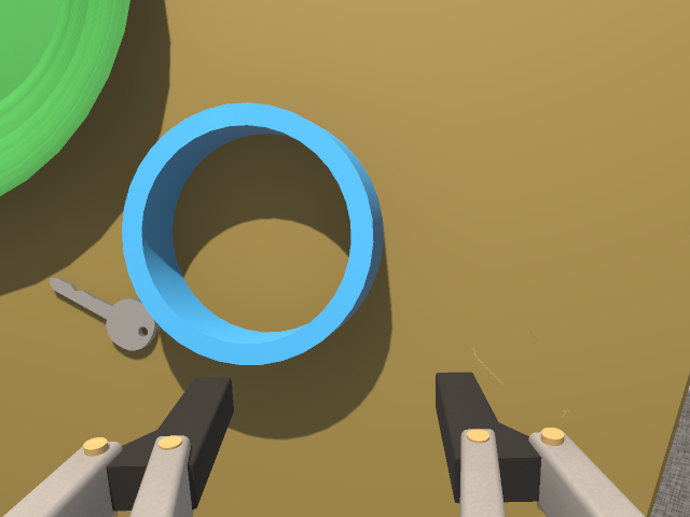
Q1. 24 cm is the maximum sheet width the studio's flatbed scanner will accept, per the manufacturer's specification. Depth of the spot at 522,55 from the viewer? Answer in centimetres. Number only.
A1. 23.2

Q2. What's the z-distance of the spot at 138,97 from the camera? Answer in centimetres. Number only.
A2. 26.3

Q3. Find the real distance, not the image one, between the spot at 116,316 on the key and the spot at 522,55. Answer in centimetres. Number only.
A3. 18.3

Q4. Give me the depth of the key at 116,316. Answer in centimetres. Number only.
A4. 26.7

